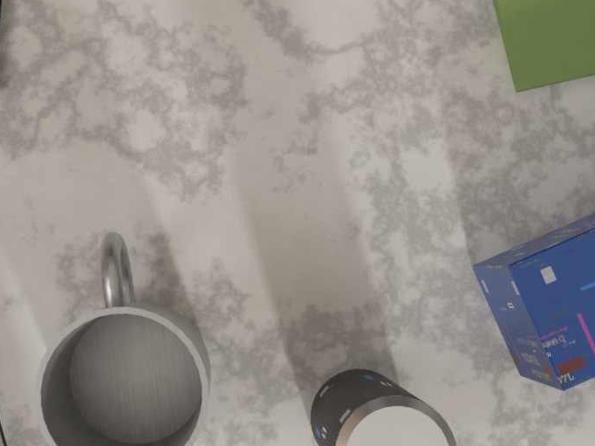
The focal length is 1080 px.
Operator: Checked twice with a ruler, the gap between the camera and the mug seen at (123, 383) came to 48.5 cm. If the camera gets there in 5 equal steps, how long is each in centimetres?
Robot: 9.7 cm
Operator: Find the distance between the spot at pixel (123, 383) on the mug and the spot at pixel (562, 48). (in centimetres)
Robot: 25.2 cm
